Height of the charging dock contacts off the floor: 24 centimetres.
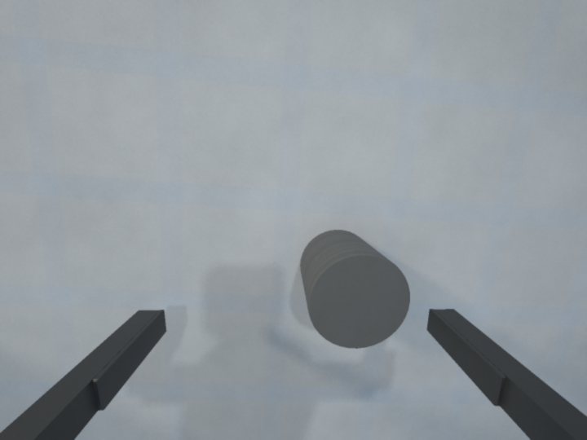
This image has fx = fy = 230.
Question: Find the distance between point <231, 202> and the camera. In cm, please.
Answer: 12

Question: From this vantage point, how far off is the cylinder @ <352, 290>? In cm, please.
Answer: 8.7

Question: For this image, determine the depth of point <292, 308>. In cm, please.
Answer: 13.2

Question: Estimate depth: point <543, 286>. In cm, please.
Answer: 13.7

